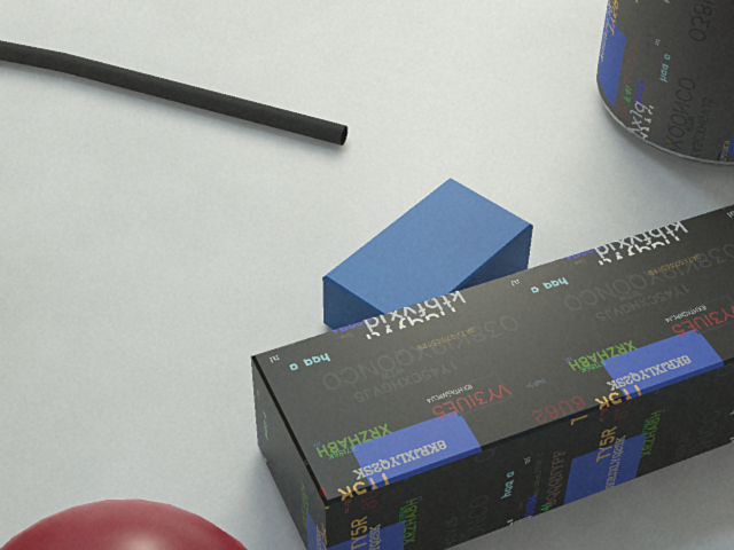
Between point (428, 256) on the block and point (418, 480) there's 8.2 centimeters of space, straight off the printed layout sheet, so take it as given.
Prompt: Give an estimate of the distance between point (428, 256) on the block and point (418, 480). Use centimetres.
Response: 8.2 cm

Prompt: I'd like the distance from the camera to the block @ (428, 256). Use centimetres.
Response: 35.6 cm

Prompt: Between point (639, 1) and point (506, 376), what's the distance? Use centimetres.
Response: 13.7 cm

